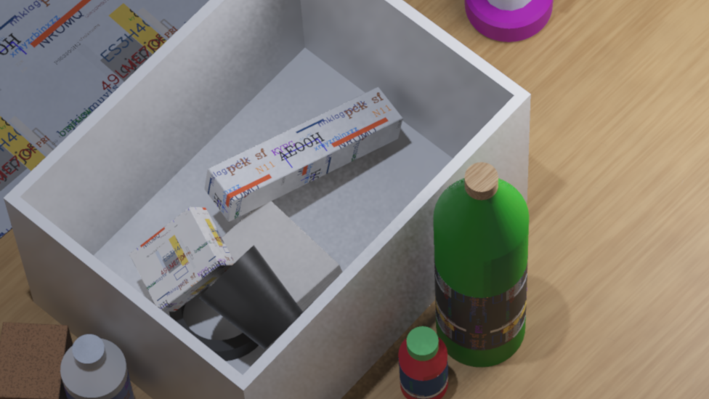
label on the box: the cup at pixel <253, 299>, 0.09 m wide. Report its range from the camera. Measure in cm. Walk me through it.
Actual size ≈ 9.0 cm (as stated)
Endpoints: (226, 271), (283, 330)
Size in the image = √((283 − 226)² + (330 − 271)²) = 82 px
Focal length ≈ 3080 px
Distance from the camera = focal length × actual size ÷ size in the image = 3080 × 9.0 ÷ 82 = 338.0 cm
